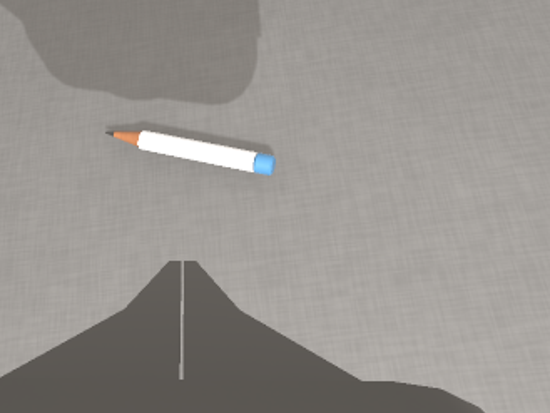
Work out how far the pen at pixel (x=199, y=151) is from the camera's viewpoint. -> Approx. 0.31m.
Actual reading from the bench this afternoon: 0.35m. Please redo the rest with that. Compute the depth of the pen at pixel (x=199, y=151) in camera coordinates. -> 0.35m.
